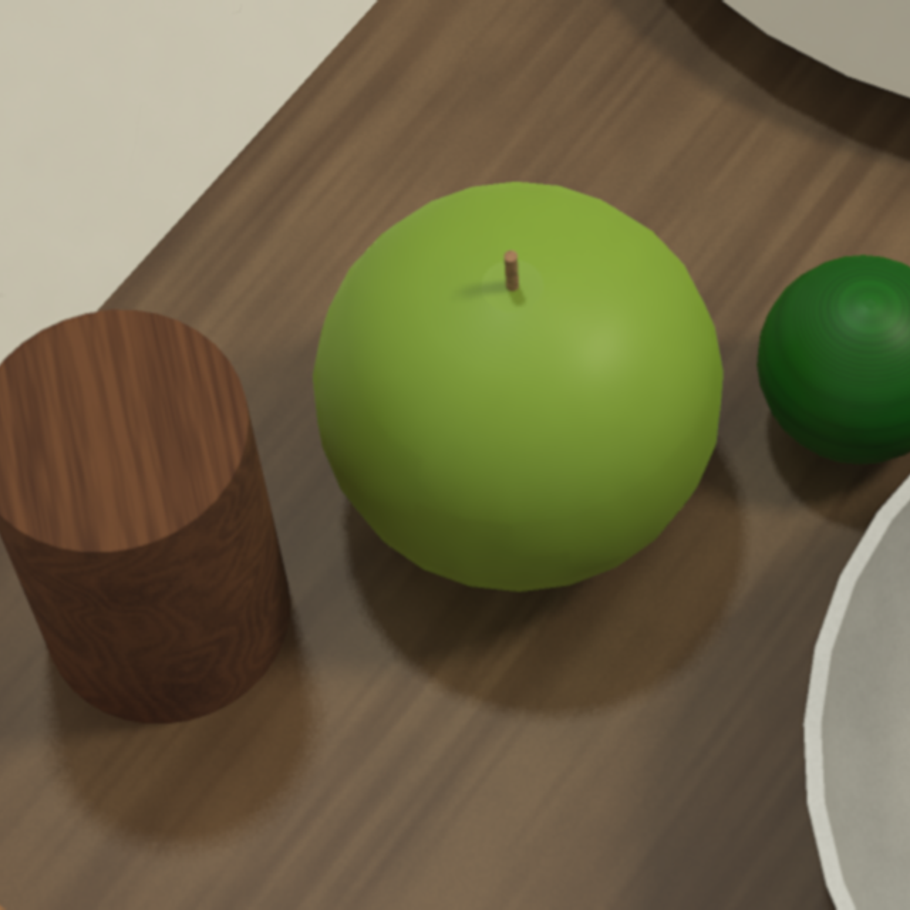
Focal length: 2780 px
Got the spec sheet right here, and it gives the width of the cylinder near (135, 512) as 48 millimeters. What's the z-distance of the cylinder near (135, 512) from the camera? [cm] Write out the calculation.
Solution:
Real span = 4.8 cm (given)
Endpoints: (10, 558), (261, 475)
Span in pixels = √((261 - 10)² + (558 - 475)²) = 264 px
Distance = focal length × real span / span in pixels = 2780 × 4.8 / 264 = 50.5 cm
